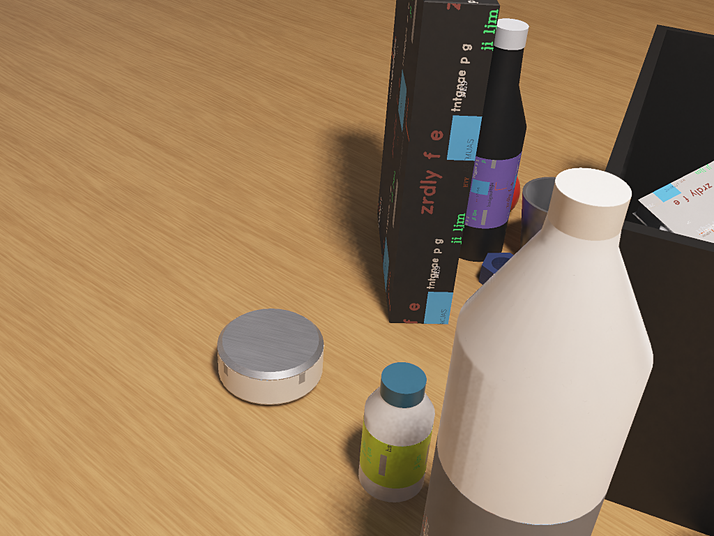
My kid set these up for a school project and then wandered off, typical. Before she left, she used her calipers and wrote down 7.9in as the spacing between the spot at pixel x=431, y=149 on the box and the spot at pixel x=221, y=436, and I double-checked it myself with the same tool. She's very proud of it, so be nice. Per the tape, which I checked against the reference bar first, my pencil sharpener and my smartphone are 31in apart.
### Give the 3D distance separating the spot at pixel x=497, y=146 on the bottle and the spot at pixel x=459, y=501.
12.3in

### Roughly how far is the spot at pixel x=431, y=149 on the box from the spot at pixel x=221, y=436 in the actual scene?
Straight line: 7.9in.

